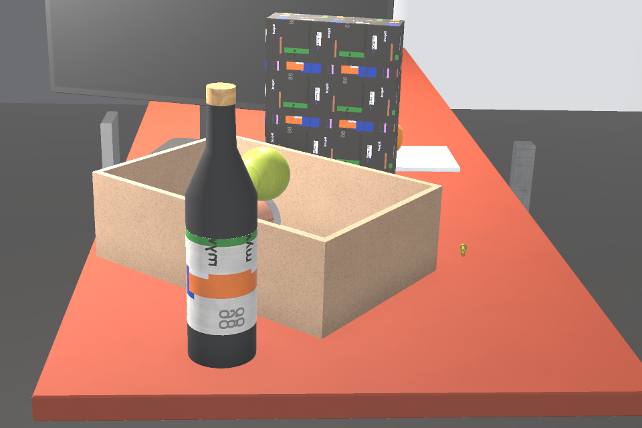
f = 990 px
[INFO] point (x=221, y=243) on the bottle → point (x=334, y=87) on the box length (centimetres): 47
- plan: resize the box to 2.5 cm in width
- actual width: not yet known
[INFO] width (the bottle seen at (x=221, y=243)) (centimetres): 7.4
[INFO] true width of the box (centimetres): 19.5
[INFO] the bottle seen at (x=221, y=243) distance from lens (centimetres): 102
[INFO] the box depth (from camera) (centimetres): 142.1
